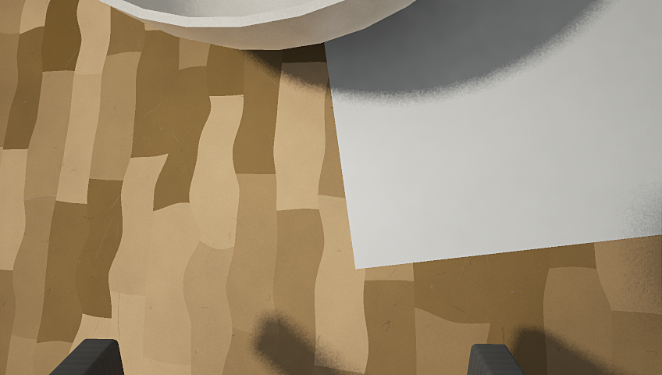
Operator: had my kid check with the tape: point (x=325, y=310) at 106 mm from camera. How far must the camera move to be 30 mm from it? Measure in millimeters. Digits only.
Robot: 76
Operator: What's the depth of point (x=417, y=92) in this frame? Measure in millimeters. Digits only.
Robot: 108
